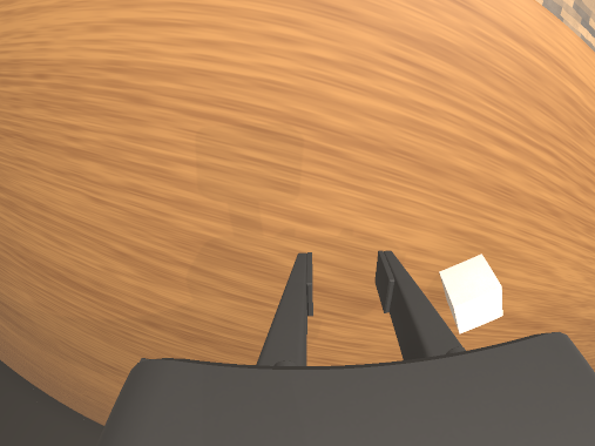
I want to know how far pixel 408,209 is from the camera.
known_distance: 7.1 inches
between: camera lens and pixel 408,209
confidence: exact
7.1 inches
